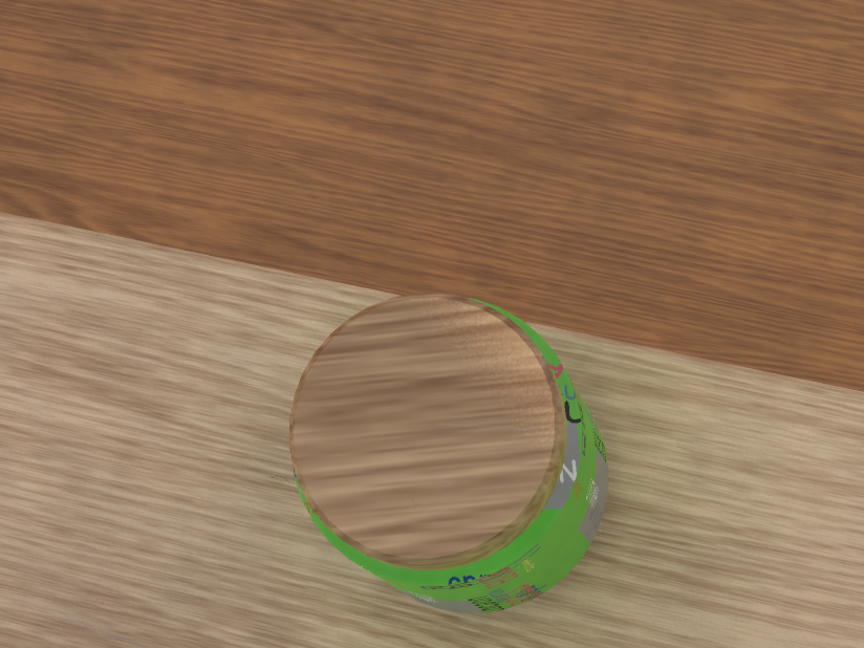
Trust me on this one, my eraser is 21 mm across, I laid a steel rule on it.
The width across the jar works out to 86 mm.
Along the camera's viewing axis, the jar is 713 mm out.
